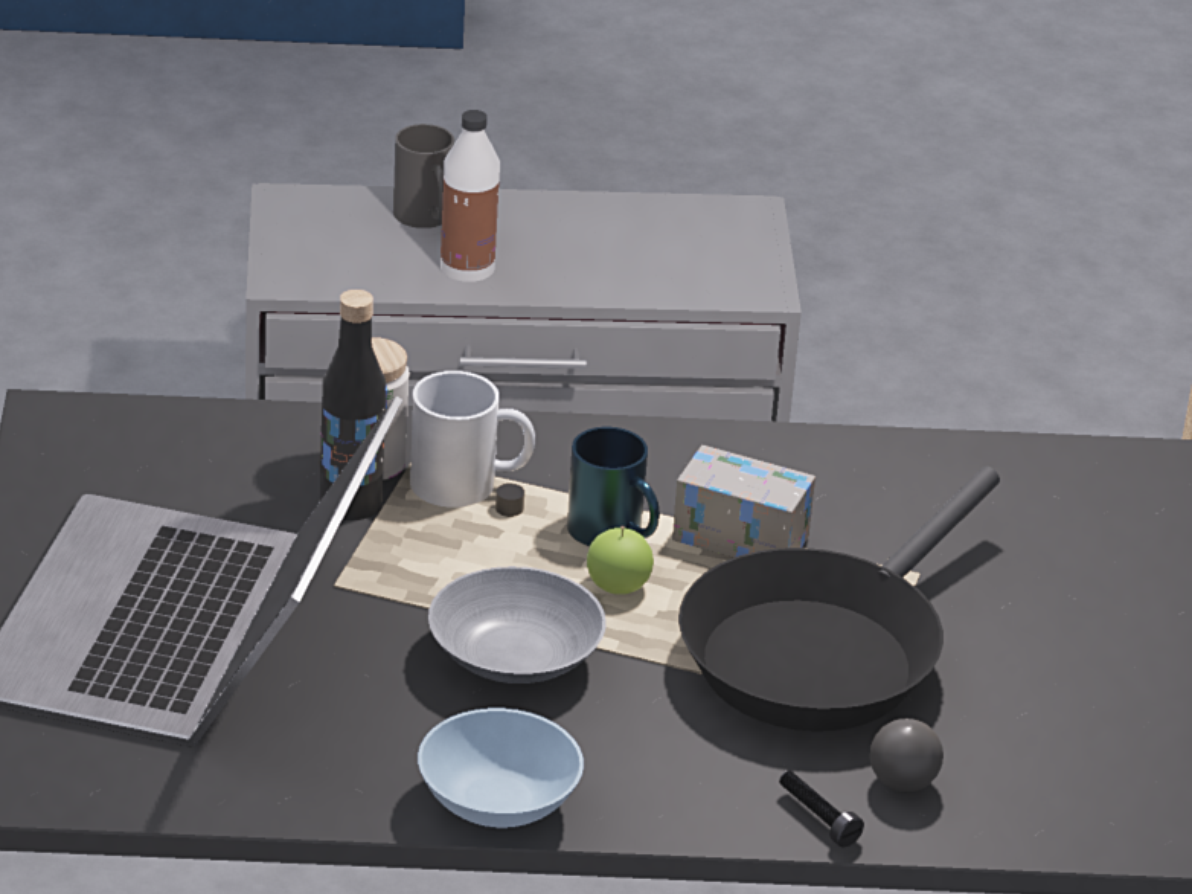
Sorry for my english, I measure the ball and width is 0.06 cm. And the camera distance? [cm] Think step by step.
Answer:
0.06 cm can't be right, so I'll go by the picture.
Physical size ~ 6.2 cm
Edges: (871, 755), (942, 755)
Size in the image = 942 - 871 = 71 px
Focal length ~ 4030 px
Distance from the camera = focal length * physical size / size in the image = 4030 * 6.2 / 71 = 351.9 cm
